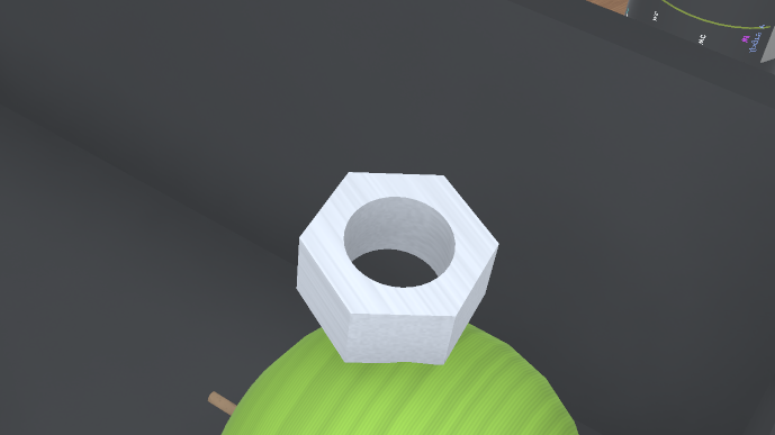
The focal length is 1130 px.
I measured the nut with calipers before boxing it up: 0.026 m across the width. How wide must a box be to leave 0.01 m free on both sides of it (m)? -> 0.046
